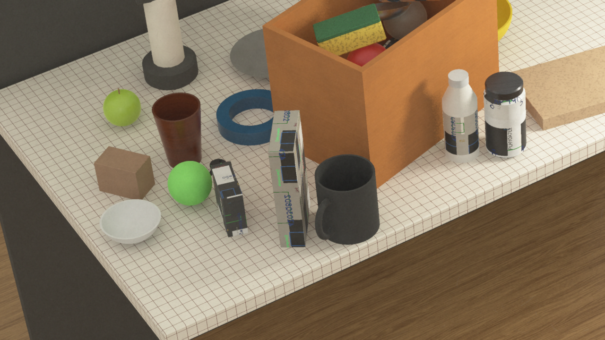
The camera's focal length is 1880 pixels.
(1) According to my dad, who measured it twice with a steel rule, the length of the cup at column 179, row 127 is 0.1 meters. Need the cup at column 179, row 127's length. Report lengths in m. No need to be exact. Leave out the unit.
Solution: 0.1
